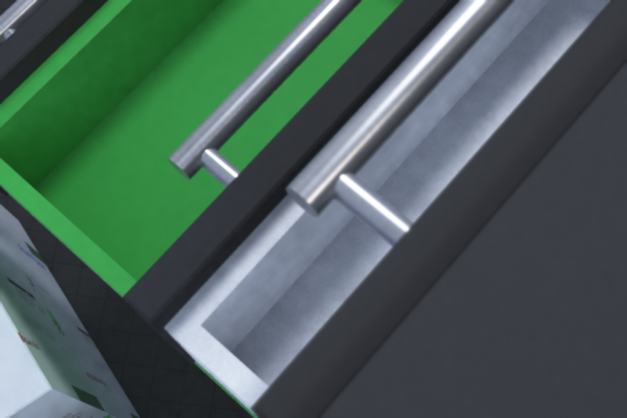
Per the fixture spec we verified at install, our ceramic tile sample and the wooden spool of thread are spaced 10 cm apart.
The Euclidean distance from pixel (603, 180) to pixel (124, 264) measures 32 cm.
